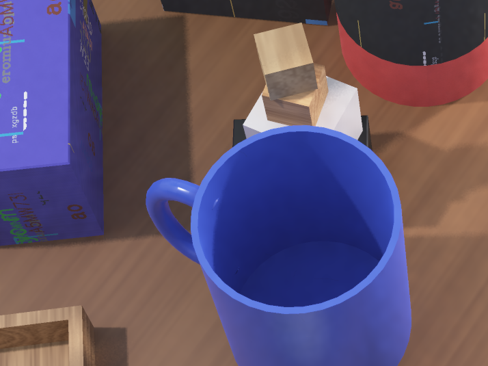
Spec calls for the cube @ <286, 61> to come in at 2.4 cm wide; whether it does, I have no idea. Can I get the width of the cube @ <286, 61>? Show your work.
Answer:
Depth: about 70.2 cm
Endpoints: (262, 67), (310, 55)
Apparent size = sqrt((310 - 262)^2 + (67 - 55)^2) = 49 px
Focal length: about 1600 px
Real size = depth * apparent size / focal length = 70.2 * 49 / 1600 = 2.1 cm
